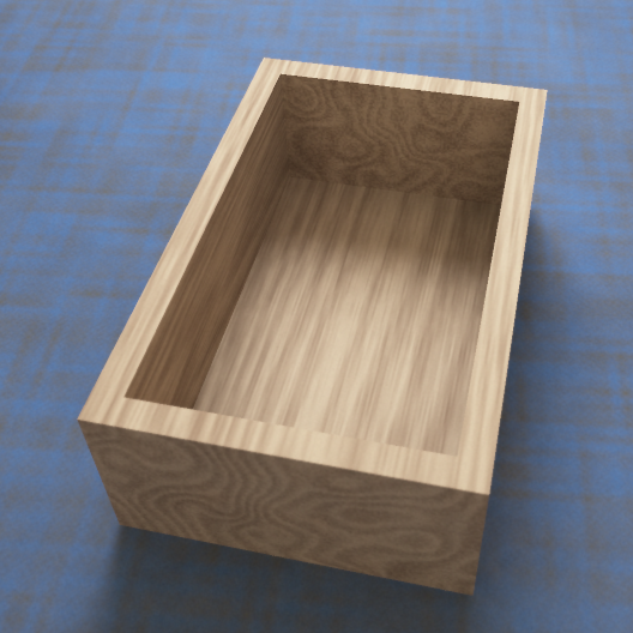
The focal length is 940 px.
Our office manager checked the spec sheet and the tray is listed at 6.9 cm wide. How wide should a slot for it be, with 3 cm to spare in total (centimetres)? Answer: 9.9
